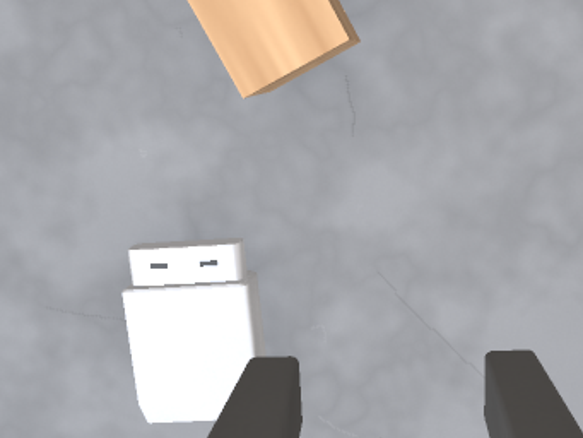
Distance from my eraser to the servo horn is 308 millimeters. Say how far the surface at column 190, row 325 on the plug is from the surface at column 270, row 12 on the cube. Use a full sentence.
A string stretched from the surface at column 190, row 325 on the plug to the surface at column 270, row 12 on the cube would measure 89 millimeters.
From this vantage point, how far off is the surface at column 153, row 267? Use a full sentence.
The surface at column 153, row 267 sits 191 millimeters from the camera.
